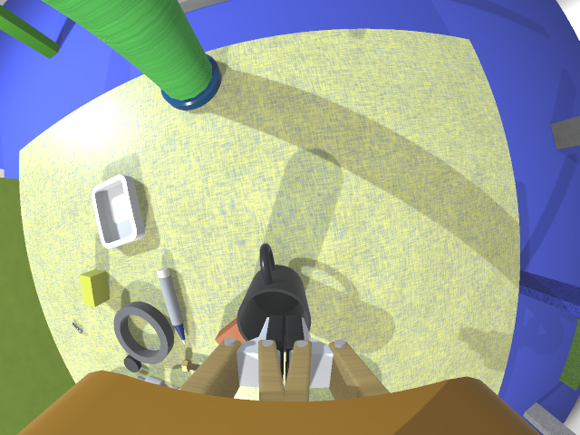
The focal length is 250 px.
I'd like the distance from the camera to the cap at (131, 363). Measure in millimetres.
around 310 mm
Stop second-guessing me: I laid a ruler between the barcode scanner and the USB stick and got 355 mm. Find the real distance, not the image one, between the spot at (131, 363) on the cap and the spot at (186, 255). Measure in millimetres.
around 238 mm
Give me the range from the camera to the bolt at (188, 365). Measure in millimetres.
around 309 mm
